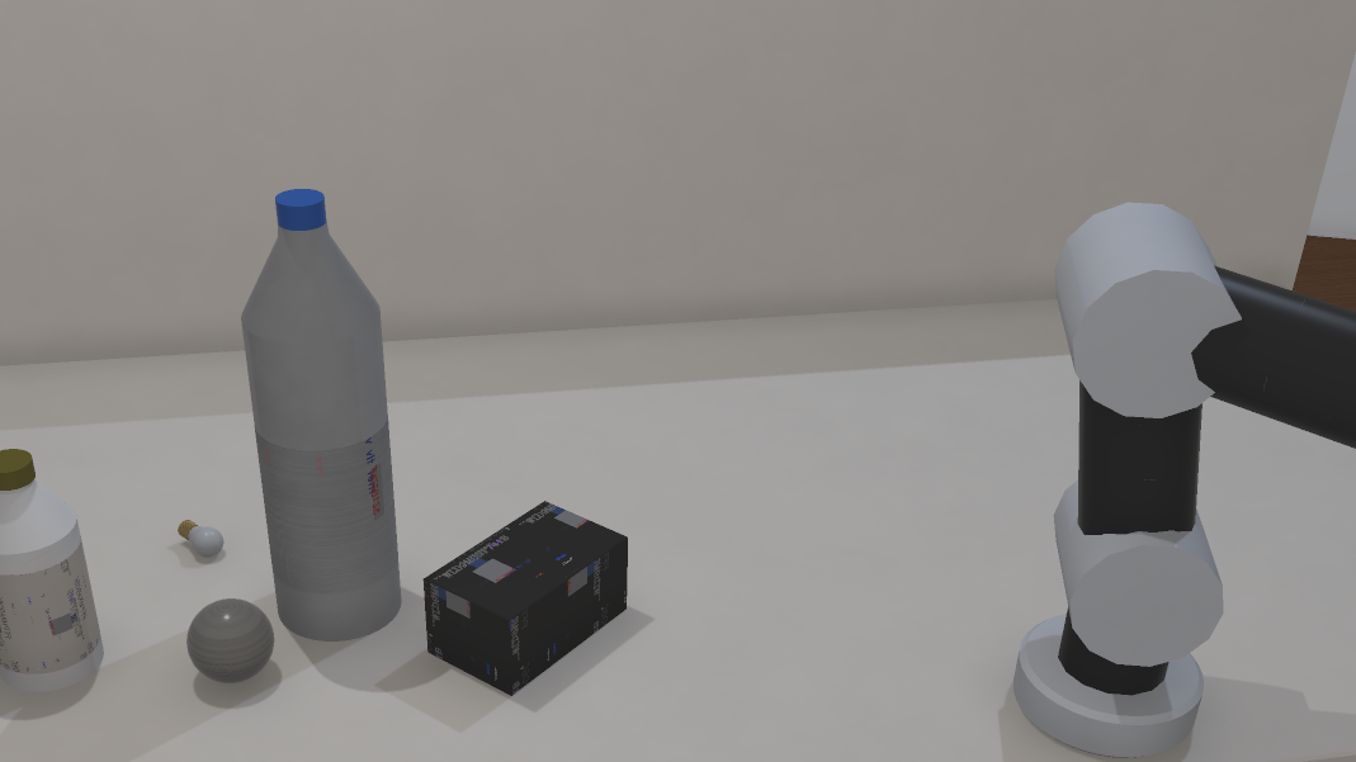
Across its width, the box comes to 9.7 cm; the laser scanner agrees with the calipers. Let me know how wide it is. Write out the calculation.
Physical size ≈ 9.7 cm (from the question)
So the width is 9.7 cm.
